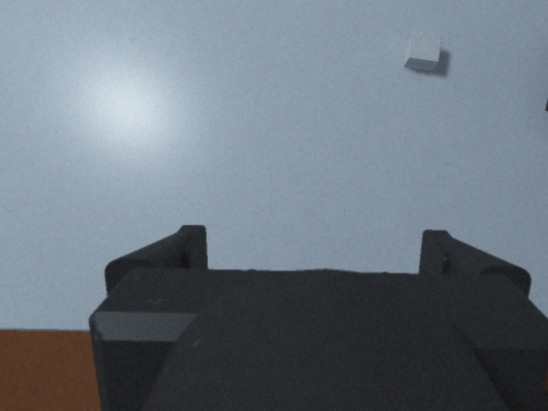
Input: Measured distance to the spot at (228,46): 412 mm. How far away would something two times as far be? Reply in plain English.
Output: That would be 824 mm.
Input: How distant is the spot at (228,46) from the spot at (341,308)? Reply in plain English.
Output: Taking depth into account, the spot at (341,308) and the spot at (228,46) are 388 mm apart.
